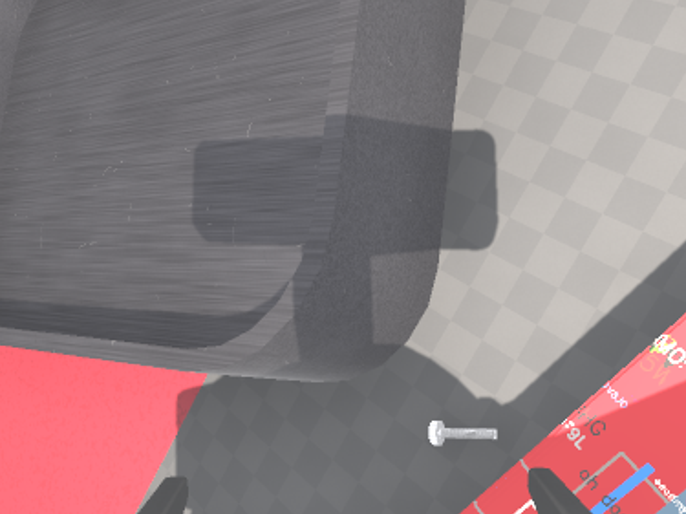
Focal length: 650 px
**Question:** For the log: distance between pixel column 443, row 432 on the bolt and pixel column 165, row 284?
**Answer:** approx 13.4 cm

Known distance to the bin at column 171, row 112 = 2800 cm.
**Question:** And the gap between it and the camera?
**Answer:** 2800 cm can't be right. It looks like about 28.3 cm.

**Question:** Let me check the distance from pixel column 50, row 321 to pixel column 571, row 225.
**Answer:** 23.4 cm or so.

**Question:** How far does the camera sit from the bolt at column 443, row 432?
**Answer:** Approximately 18.4 cm.

